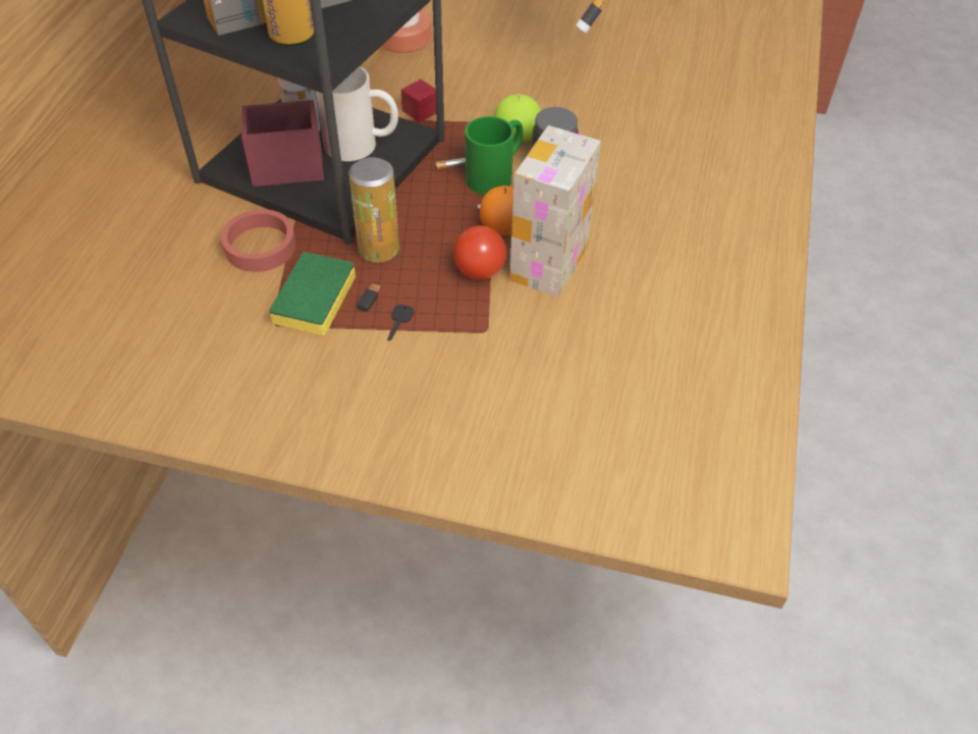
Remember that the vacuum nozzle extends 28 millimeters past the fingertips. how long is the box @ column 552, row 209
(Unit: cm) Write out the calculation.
Depth ≈ 116.8 cm
Edge pixels: (540, 290), (561, 130)
Apparent size = √((561 − 540)² + (290 − 130)²) = 161 px
Focal length ≈ 960 px
True size = depth × apparent size / focal length = 116.8 × 161 / 960 = 19.6 cm
